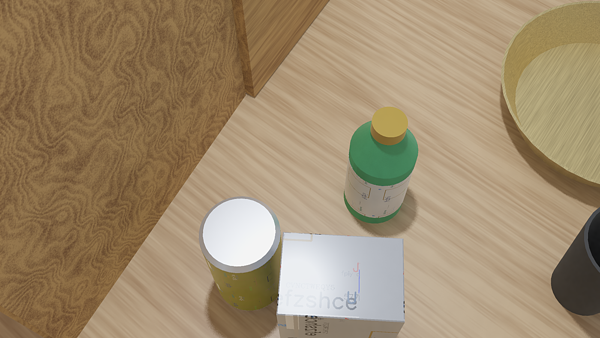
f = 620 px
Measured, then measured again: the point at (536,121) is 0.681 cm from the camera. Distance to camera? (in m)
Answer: 0.681 cm can't be right. It looks like about 0.681m.
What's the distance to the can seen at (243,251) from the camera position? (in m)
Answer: ~0.49m.
